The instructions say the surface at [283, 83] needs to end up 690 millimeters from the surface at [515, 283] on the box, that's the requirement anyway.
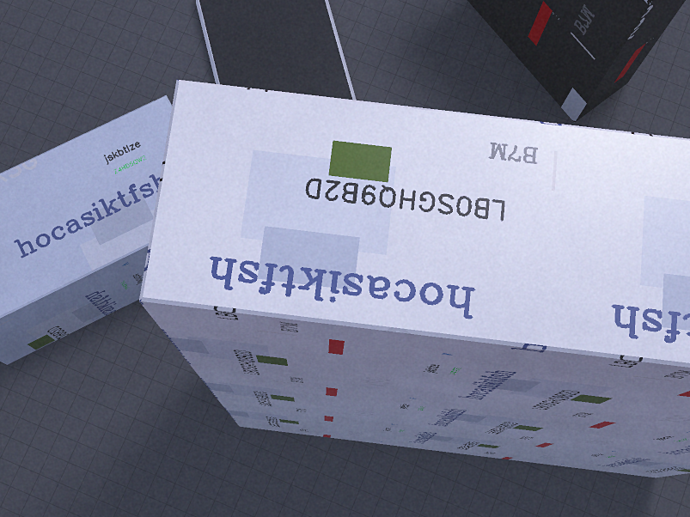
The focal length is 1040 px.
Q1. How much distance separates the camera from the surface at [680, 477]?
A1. 512 millimeters

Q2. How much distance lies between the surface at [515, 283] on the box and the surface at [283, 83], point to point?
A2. 345 millimeters

